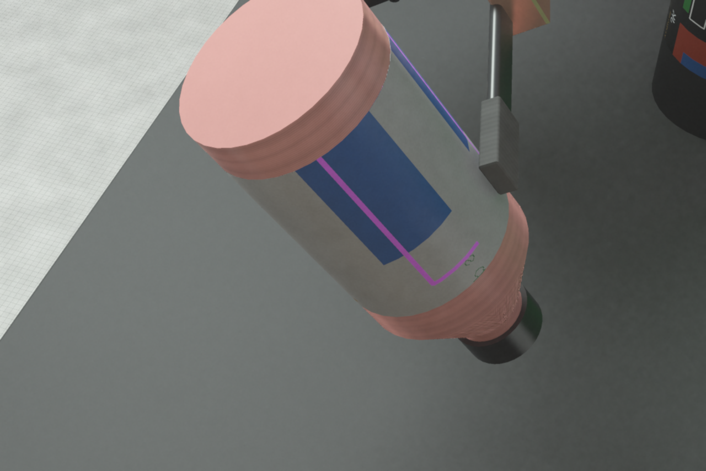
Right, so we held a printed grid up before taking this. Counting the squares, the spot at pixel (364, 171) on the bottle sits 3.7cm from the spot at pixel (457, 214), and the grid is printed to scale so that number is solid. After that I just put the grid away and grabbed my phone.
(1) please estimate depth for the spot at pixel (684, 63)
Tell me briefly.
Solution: 62.2cm from the camera.
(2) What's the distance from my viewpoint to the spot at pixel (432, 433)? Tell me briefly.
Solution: Depth: 51.7cm.
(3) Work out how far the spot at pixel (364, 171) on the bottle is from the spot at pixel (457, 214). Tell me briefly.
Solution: 3.7cm, going by the figure you gave.
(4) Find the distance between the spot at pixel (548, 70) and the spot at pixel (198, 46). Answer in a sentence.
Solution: It comes to 116.7cm.
